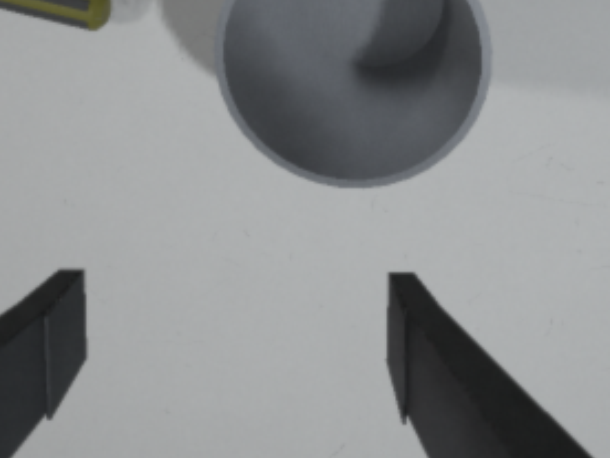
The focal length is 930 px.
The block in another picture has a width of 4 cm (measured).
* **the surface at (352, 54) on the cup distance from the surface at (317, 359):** 15 cm.
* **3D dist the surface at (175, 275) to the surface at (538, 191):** 17 cm.
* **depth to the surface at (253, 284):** 43 cm.
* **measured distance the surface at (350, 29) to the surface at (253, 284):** 13 cm.
